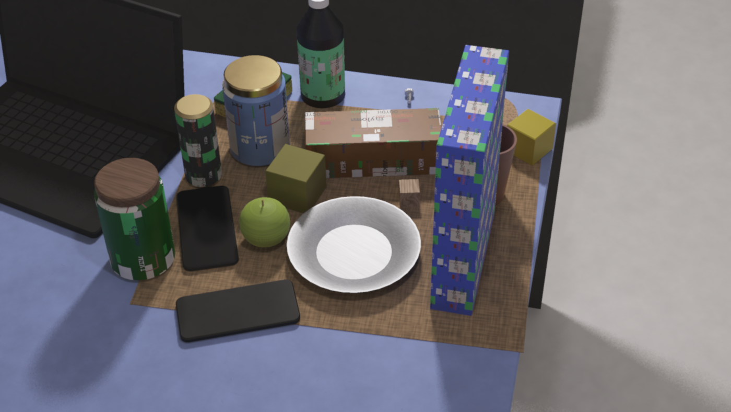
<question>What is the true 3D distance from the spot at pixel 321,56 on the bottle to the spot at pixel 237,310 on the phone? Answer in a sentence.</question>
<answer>As the crow flies, the spot at pixel 321,56 on the bottle to the spot at pixel 237,310 on the phone is 0.44 m.</answer>
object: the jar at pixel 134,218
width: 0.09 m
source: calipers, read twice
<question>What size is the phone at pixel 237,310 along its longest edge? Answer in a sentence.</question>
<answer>The longest visible dimension of the phone at pixel 237,310 is 0.16 m.</answer>
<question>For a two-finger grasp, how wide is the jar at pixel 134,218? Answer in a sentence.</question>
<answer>The span of the jar at pixel 134,218 from edge to edge is 0.09 m.</answer>
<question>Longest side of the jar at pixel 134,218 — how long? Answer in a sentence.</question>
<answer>Along its longest axis, the jar at pixel 134,218 measures 0.17 m.</answer>
